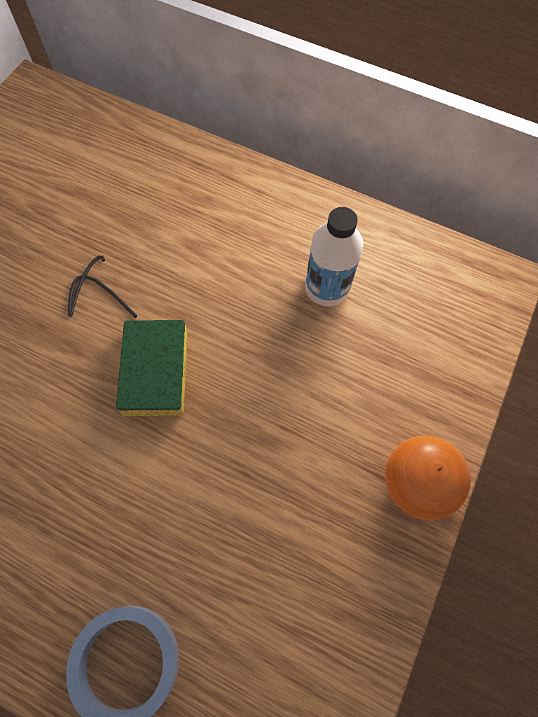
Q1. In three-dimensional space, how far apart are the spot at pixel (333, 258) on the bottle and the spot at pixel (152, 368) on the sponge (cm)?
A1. Going straight from the spot at pixel (333, 258) on the bottle to the spot at pixel (152, 368) on the sponge covers 23.3cm.

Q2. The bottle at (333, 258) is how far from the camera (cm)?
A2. The z-distance from the camera to the bottle at (333, 258) is 57.5cm.

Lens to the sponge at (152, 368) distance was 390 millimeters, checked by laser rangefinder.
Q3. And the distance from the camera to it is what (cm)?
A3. The sponge at (152, 368) is at a depth of 39cm.

